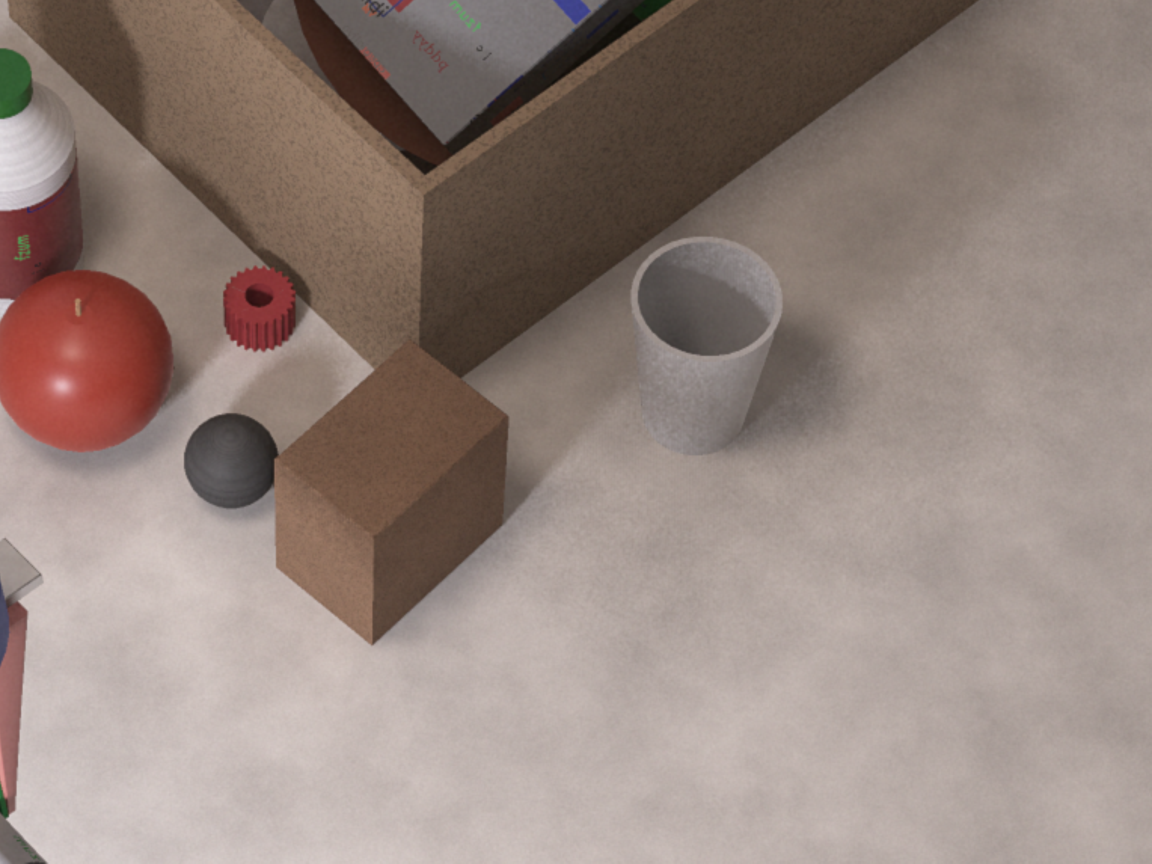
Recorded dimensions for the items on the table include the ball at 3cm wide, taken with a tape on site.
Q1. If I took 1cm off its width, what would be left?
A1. 2cm

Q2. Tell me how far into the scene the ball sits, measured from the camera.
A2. 156cm

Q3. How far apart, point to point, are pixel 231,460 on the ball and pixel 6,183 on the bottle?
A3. 12cm

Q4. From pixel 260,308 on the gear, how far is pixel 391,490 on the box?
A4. 13cm

